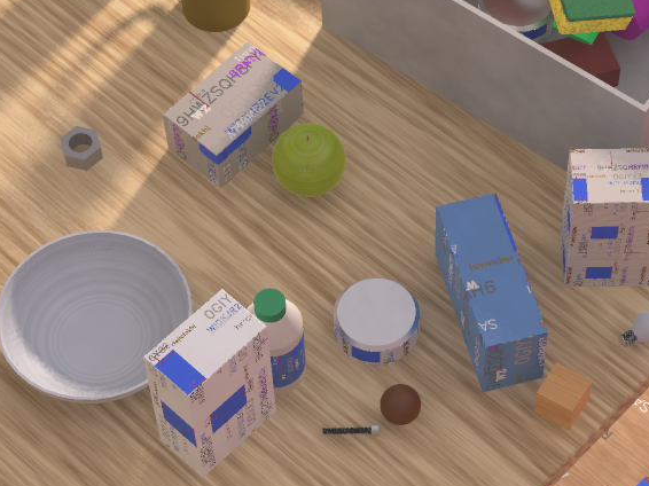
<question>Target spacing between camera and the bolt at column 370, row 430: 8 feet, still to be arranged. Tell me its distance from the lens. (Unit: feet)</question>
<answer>6.8 feet.</answer>
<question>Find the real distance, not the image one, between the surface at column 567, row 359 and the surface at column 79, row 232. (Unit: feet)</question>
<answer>1.6 feet.</answer>
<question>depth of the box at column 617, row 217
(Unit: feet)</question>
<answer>6.7 feet.</answer>
